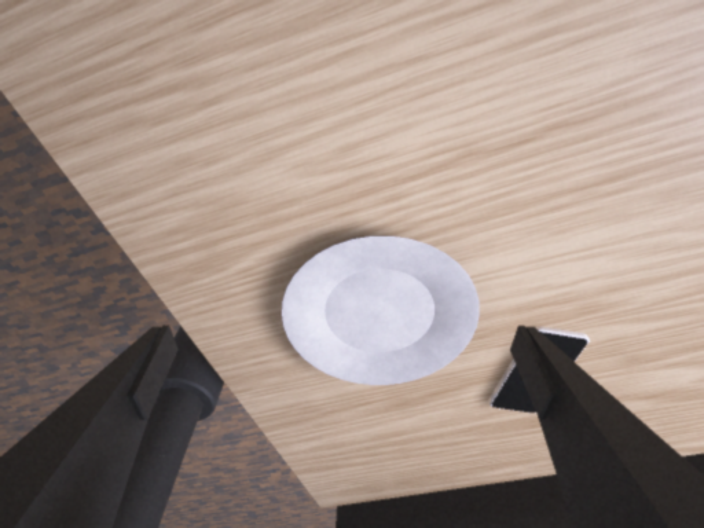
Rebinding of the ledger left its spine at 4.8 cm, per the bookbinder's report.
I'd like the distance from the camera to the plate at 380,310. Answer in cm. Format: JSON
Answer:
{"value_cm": 45.5}
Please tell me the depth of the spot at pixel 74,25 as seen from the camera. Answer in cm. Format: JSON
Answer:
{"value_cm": 30.9}
